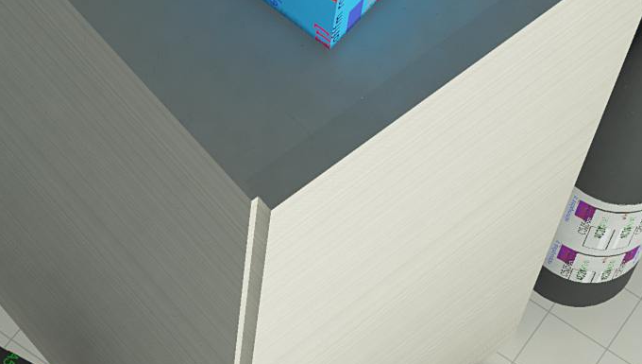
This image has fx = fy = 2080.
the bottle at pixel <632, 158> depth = 1.25 meters
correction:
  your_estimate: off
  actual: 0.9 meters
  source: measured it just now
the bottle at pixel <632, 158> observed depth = 0.9 meters
